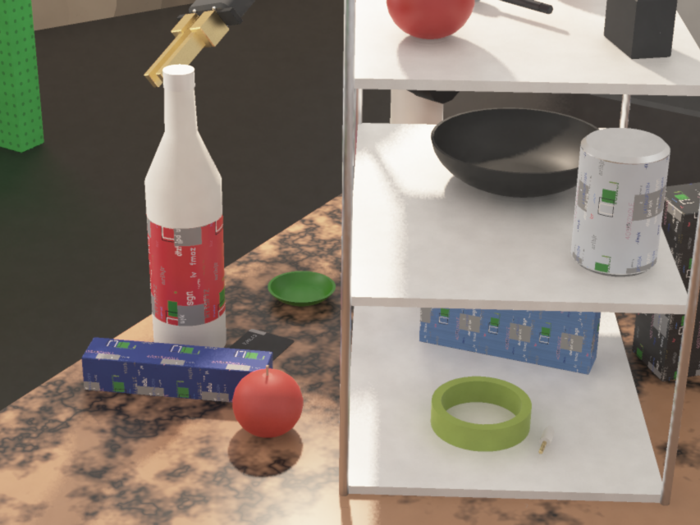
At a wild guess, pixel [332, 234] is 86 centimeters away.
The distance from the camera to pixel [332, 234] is 174.8 centimeters.
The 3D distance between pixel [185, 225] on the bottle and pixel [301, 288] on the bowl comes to 24 centimeters.
